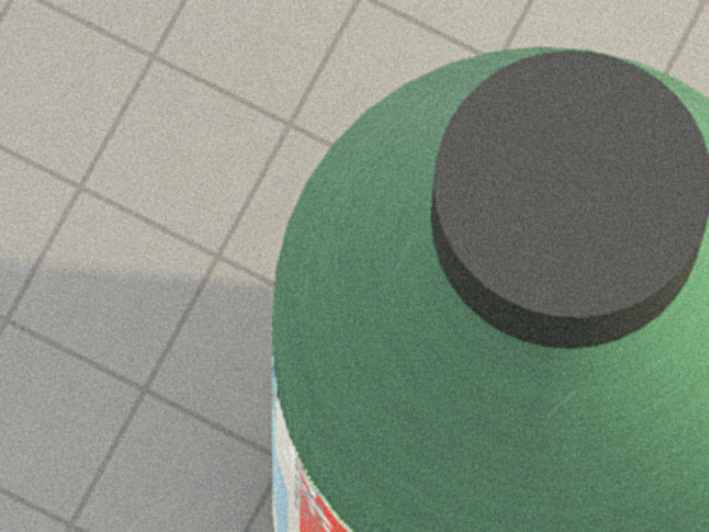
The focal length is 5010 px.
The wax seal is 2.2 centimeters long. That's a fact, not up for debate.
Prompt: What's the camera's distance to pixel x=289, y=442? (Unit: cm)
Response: About 60 centimeters.

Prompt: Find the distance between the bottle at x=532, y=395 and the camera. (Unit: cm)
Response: I'd estimate 55.8 centimeters.

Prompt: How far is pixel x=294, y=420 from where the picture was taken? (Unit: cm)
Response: About 58.7 centimeters from the camera.

